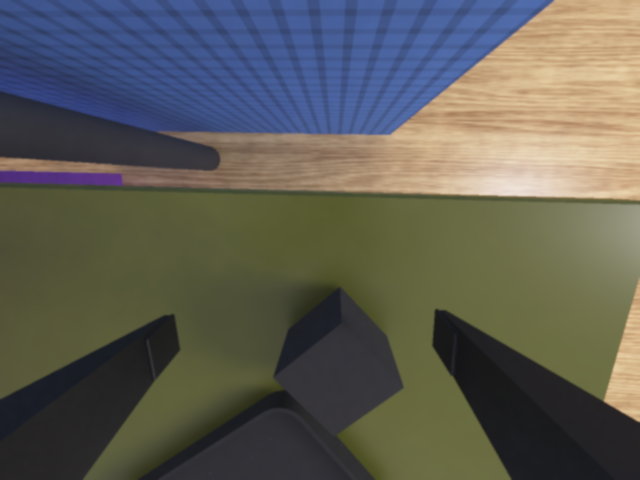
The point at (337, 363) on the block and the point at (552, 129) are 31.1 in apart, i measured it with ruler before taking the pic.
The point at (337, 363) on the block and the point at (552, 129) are 31.1 in apart.
